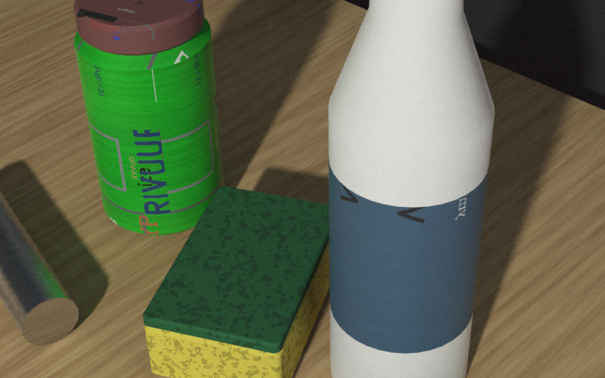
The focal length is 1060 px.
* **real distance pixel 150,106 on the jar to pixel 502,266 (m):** 0.187
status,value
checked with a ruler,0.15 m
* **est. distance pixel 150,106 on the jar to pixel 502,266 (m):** 0.15
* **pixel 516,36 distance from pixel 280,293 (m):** 0.281
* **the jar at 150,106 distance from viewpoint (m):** 0.391
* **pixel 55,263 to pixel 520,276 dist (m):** 0.183
